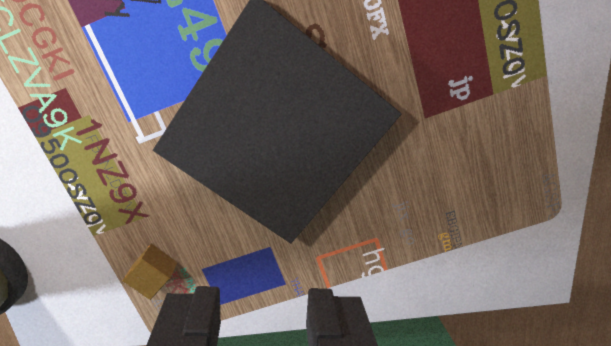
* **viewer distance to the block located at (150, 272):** 13.3 inches
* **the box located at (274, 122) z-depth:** 12.4 inches
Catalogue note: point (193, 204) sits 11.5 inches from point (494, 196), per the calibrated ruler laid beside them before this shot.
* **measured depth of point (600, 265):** 47.8 inches
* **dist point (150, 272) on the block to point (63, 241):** 4.1 inches
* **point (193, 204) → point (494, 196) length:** 11.5 inches
